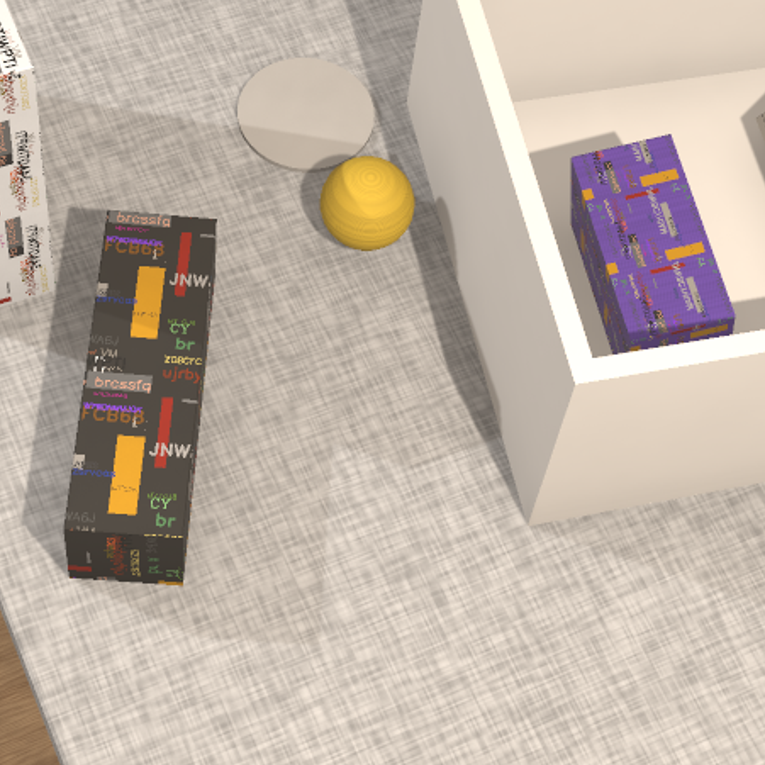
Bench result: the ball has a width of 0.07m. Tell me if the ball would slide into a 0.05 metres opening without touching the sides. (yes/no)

No

